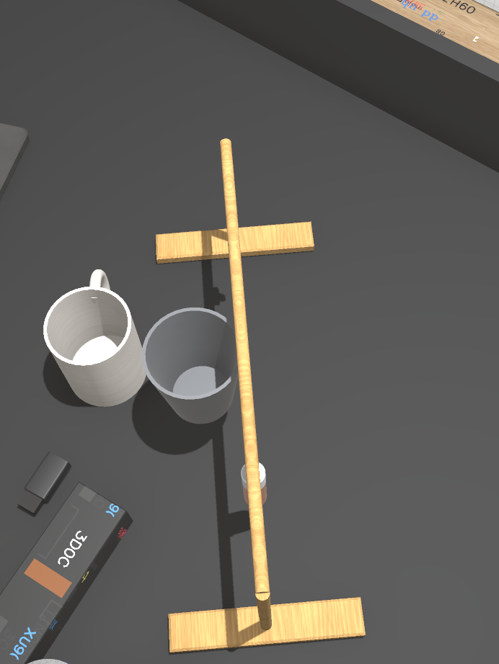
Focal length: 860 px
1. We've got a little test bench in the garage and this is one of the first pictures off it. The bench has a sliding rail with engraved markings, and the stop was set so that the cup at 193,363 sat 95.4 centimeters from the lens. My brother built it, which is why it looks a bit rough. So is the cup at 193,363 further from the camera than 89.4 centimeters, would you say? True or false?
true
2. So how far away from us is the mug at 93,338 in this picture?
~103.6 centimeters
